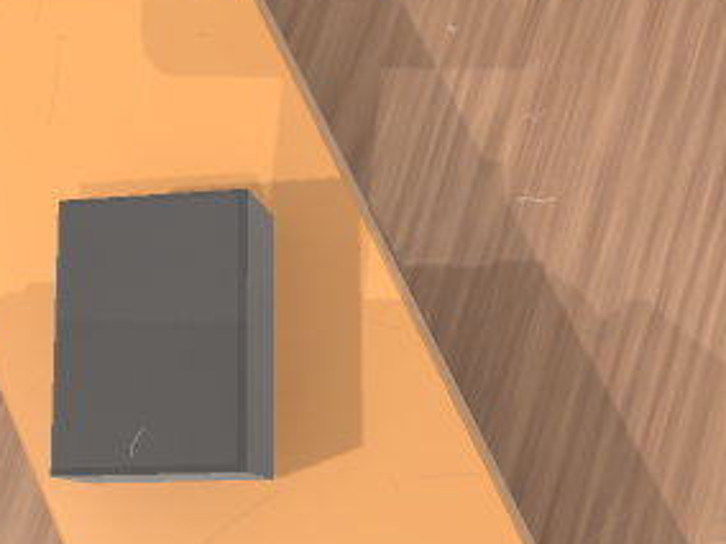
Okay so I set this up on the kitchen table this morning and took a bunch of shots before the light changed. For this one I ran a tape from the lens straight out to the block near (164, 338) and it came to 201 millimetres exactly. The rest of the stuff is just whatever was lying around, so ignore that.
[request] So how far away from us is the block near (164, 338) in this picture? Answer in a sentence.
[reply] The camera sees the block near (164, 338) at a depth of 201 millimetres.
